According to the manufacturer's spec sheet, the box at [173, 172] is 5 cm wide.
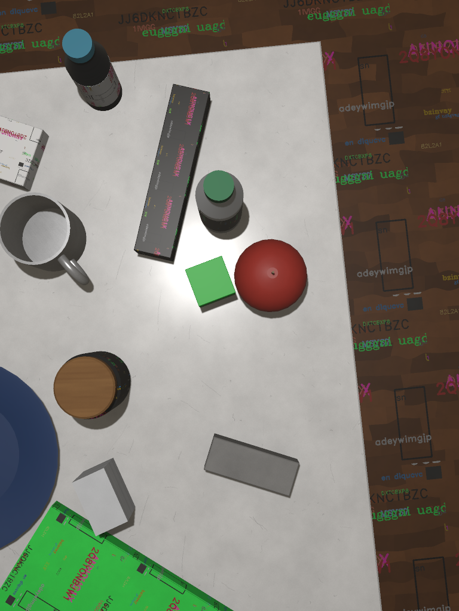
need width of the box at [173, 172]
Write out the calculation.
Actual span = 5.0 cm (given)
There's nothing to calculate: the width is 5.0 cm.
